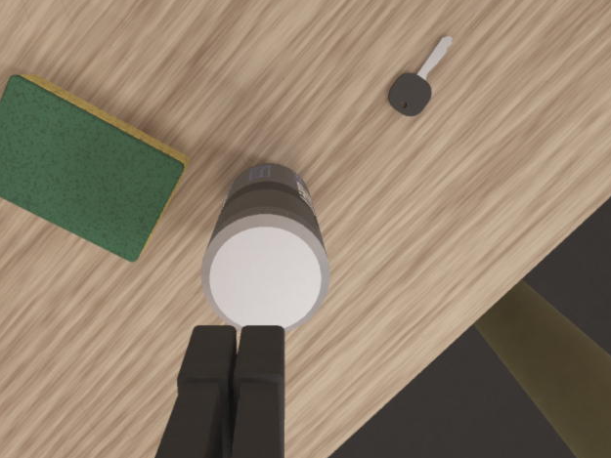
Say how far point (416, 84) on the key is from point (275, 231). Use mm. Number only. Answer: 164
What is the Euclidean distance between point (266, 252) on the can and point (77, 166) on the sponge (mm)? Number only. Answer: 151
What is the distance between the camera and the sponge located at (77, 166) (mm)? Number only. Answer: 313
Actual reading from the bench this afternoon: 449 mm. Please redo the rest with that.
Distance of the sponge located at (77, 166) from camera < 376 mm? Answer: No.
